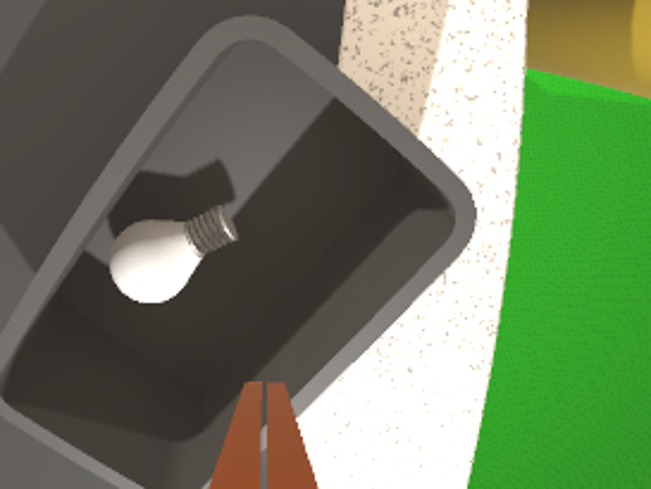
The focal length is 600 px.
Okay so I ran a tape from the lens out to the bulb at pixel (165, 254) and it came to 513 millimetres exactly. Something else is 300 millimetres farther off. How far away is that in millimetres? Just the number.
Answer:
813
